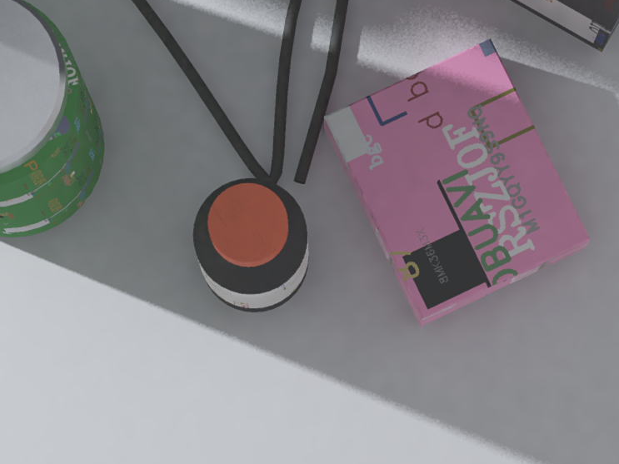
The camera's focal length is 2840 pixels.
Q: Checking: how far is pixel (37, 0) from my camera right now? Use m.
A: 1.178
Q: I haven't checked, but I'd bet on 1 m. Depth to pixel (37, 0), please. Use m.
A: 1.178
